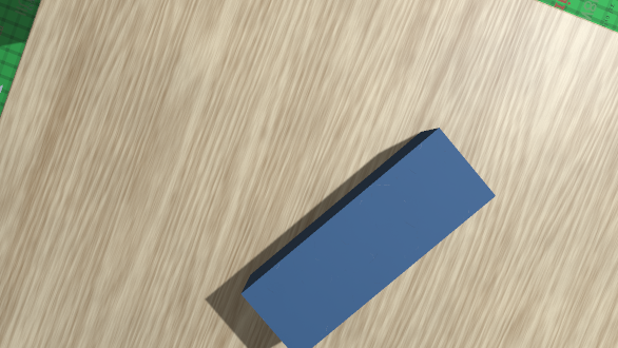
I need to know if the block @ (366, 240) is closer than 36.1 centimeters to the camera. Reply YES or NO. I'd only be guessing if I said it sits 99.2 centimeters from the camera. YES
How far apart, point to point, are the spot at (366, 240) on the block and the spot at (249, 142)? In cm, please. ~11.4 centimeters
